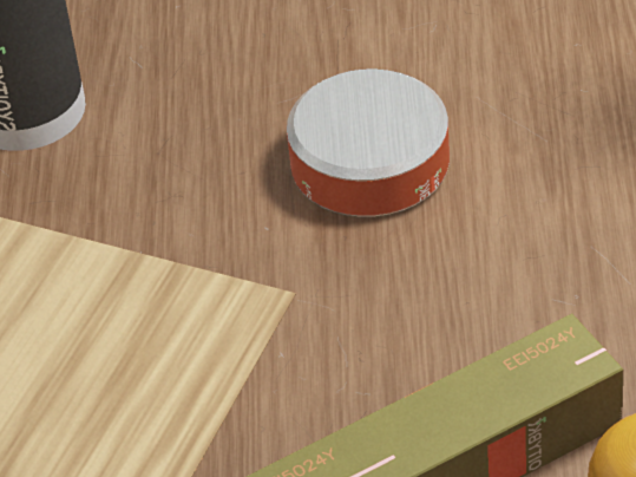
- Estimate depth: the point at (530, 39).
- 50.8 inches.
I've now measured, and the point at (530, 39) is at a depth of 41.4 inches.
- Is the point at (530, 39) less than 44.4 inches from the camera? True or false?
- true
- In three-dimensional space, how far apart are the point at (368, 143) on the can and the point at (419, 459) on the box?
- It comes to 7 inches.
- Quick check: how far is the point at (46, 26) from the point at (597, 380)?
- It comes to 11.5 inches.
